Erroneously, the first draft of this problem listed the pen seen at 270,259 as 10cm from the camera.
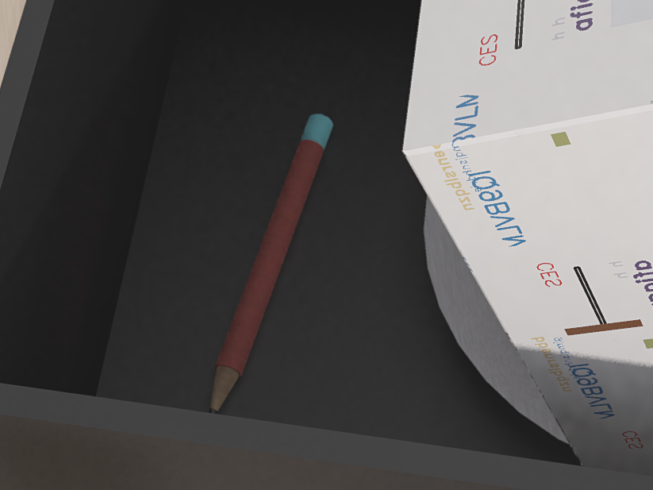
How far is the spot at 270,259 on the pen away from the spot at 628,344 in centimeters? 19 cm
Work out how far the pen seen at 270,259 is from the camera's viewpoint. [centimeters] 48.3 cm
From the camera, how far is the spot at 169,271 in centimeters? 49 cm
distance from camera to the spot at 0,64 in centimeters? 53.2 cm
